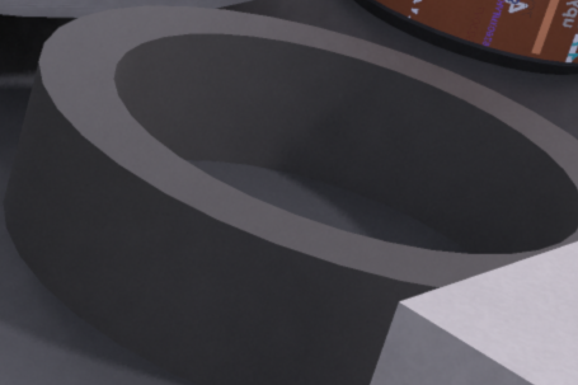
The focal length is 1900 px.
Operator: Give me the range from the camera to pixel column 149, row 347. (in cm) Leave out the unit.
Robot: 26.2
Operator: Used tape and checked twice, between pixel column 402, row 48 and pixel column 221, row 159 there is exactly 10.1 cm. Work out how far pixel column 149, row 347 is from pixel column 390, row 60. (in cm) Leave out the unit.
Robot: 9.3
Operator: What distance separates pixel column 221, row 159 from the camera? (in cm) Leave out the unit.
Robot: 33.4
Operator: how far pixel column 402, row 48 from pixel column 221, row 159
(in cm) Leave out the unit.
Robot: 10.1
